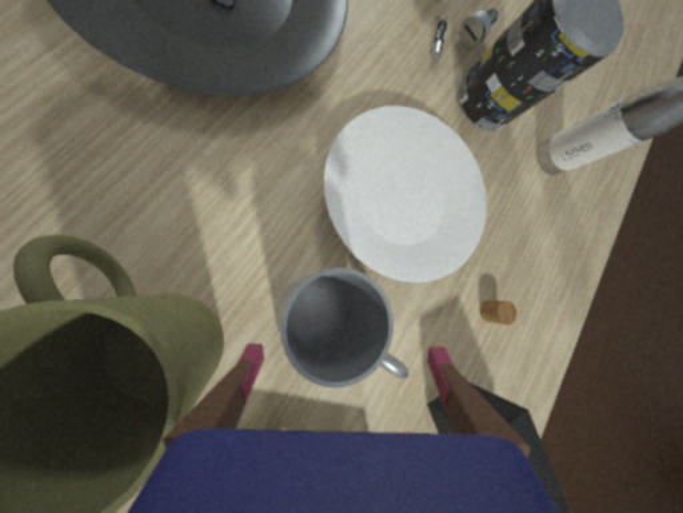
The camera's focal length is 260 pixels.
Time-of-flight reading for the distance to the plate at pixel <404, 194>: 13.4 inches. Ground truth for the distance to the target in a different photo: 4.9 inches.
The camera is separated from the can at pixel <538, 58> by 11.2 inches.
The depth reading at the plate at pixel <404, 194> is 13.4 inches.
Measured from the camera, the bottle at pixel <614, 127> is 12.9 inches away.
